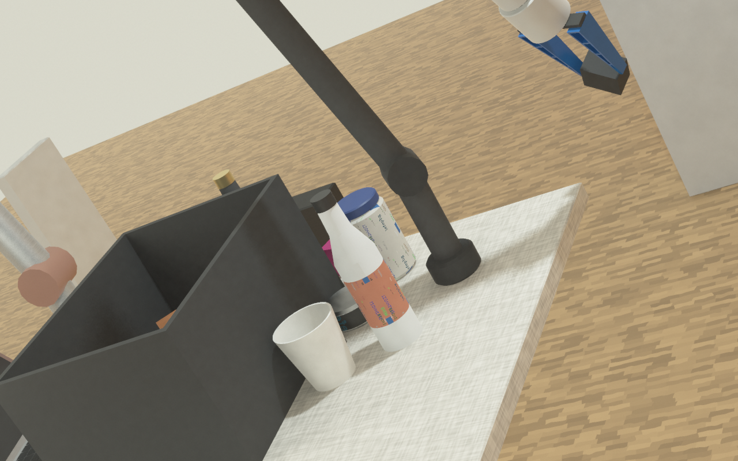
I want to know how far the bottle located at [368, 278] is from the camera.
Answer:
160 cm.
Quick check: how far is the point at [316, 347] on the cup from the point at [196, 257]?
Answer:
38 cm.
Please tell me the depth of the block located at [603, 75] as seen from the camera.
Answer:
168 cm.
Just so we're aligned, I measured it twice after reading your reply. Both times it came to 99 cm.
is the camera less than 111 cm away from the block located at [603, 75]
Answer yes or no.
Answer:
Yes.
